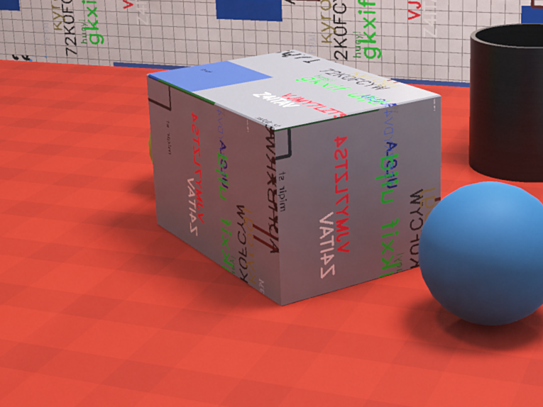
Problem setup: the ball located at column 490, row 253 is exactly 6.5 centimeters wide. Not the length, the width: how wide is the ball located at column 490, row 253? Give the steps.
True span: about 6.5 cm (as stated)
No estimate is needed, so the answer is 6.5 cm.
